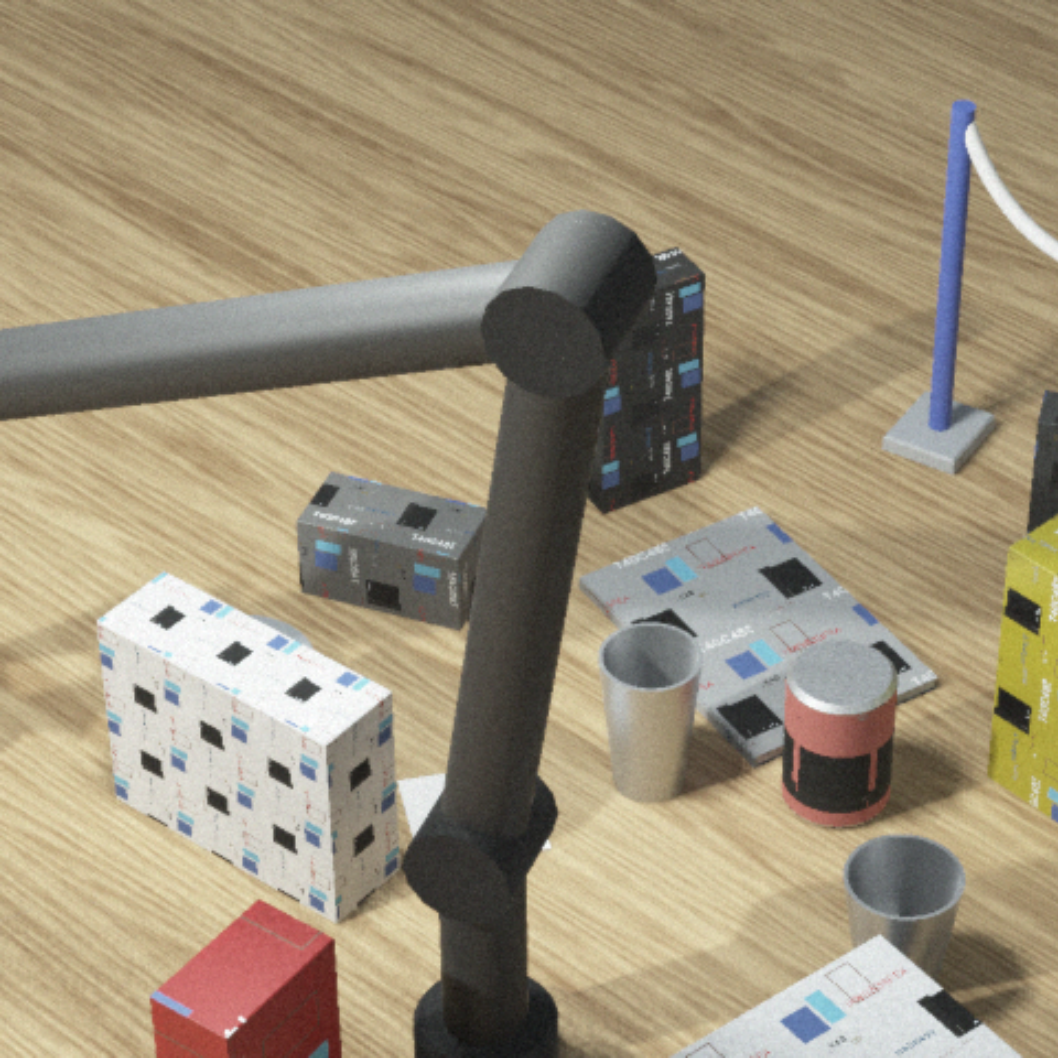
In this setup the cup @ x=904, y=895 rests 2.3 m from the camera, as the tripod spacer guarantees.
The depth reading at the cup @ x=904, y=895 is 2.3 m.
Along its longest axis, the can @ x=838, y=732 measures 0.12 m.
